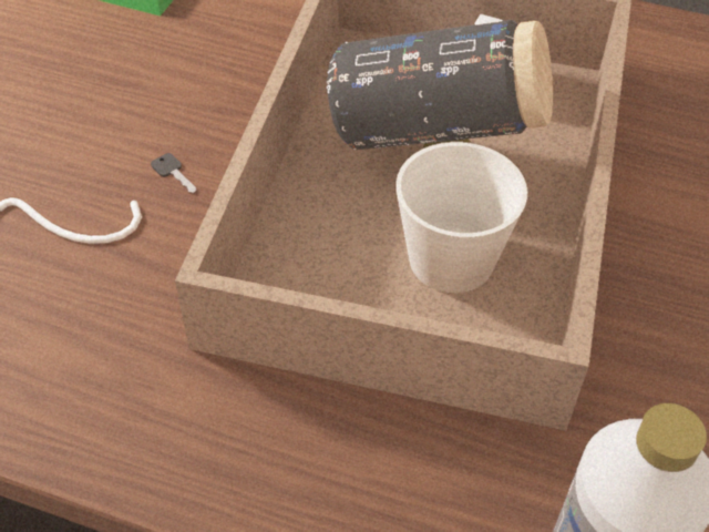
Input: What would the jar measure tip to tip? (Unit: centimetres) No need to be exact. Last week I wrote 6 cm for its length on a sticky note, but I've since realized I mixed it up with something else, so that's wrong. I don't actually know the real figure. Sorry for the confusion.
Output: 16 cm.
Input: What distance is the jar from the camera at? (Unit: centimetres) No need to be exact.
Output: 69 cm.
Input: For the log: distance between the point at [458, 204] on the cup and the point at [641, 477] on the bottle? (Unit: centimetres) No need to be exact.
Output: 30 cm.
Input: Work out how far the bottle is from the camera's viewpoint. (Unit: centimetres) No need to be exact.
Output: 48 cm.
